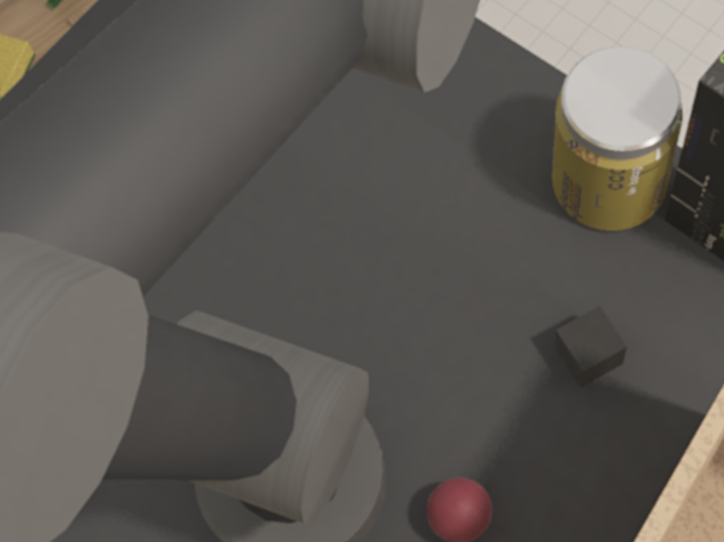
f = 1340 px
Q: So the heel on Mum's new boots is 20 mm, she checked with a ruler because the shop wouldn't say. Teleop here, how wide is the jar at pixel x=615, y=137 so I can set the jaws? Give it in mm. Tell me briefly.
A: About 74 mm across.
